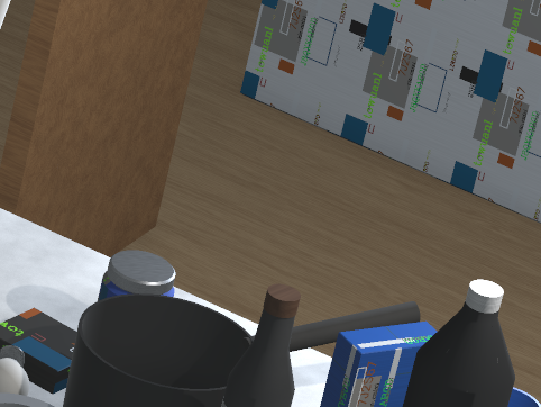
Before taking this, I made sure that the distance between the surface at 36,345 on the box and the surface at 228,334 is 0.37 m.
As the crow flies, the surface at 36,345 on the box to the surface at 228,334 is 0.37 m.
